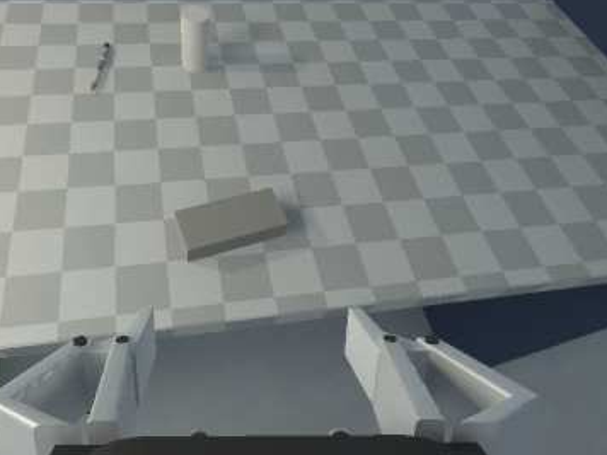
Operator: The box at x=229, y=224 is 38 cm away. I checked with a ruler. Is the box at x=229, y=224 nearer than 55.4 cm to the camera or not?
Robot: yes
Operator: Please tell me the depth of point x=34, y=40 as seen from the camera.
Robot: 48.9 cm
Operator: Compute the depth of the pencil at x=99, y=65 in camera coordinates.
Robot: 48 cm
